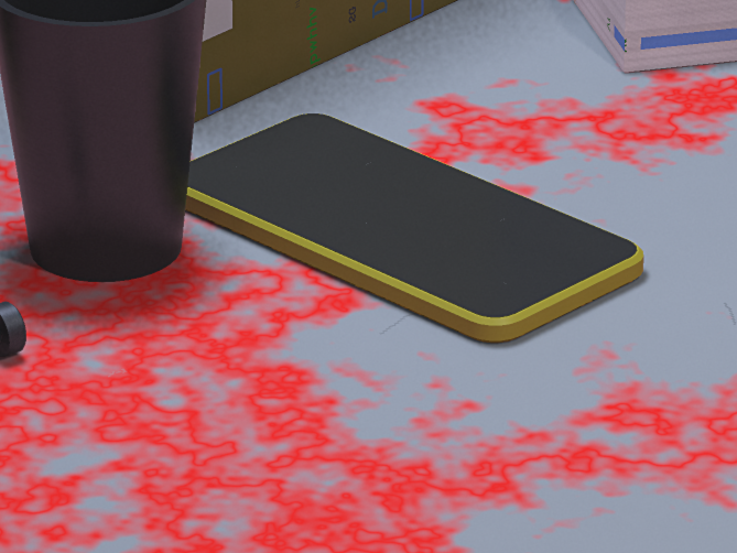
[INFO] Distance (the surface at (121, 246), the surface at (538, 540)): 193 mm
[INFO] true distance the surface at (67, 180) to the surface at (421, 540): 184 mm
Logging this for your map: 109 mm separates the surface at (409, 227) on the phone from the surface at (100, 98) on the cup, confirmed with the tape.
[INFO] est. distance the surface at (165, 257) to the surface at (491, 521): 178 mm
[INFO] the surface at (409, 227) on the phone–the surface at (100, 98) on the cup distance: 109 mm
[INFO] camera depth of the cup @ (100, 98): 1296 mm
